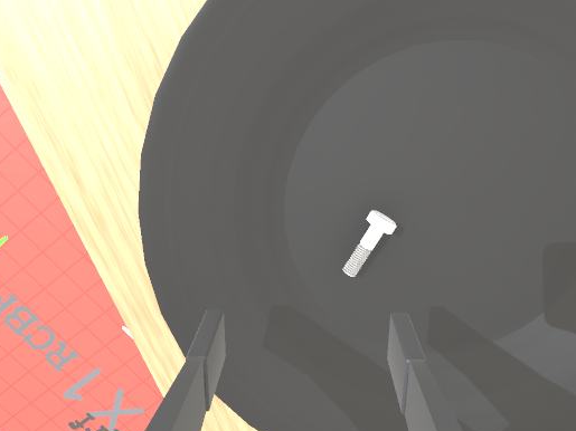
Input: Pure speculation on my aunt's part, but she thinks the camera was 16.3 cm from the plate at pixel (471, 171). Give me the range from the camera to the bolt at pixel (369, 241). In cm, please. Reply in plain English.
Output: Roughly 14.8 cm from the viewpoint.
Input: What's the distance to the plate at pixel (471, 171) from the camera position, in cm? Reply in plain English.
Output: Depth: 14.8 cm.
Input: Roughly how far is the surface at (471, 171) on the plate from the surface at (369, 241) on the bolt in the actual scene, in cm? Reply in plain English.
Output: Close to 4 cm.
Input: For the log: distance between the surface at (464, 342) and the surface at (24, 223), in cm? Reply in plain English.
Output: I get 15.9 cm.
